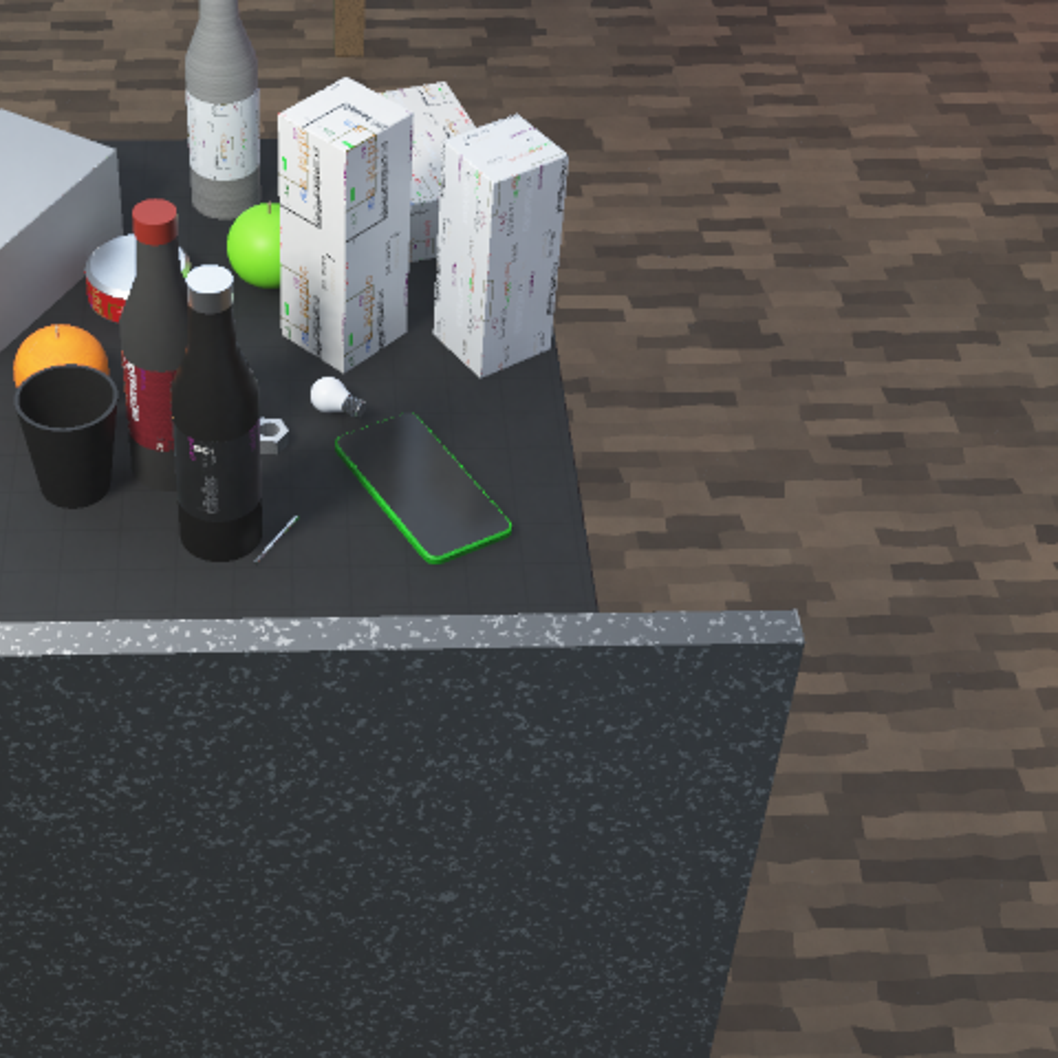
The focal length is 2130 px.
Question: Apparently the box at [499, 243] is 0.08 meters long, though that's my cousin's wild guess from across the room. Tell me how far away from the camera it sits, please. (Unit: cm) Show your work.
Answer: True span: about 19.9 cm
Edges: (494, 372), (506, 118)
Apparent span = sqrt((506 - 494)^2 + (372 - 118)^2) = 254 px
Depth = focal length * true span / apparent span = 2130 * 19.9 / 254 = 166.9 cm
